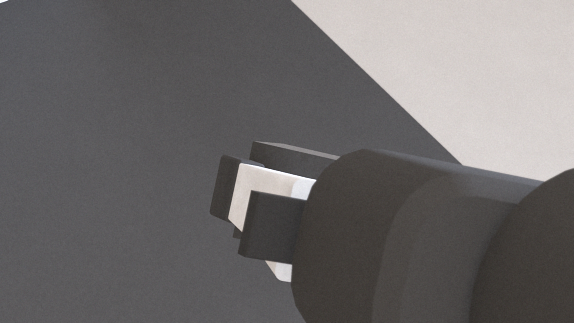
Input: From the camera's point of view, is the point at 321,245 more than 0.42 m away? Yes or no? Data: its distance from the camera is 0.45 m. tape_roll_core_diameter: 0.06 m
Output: Yes
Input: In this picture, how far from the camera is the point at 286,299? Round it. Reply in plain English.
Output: The depth of the point at 286,299 is 1.04 m.
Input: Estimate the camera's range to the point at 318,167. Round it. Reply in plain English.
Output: The range from the camera to the point at 318,167 is 0.58 m.
